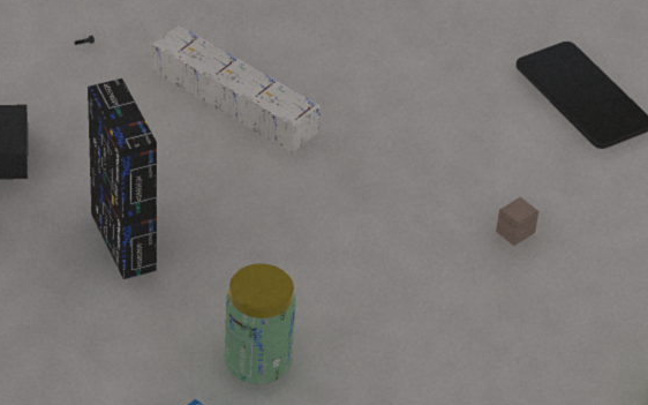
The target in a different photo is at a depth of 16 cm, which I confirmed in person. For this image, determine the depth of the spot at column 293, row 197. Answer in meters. 2.18
